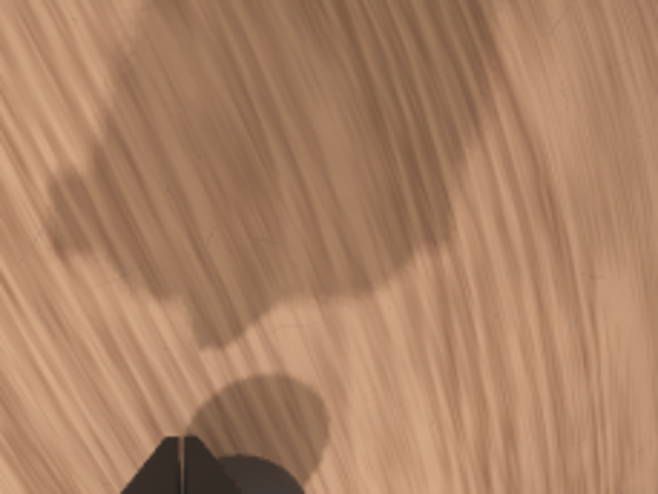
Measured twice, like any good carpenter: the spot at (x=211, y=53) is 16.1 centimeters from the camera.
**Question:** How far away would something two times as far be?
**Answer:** 32.2 centimeters

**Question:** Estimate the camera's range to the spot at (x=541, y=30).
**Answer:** 18.3 centimeters

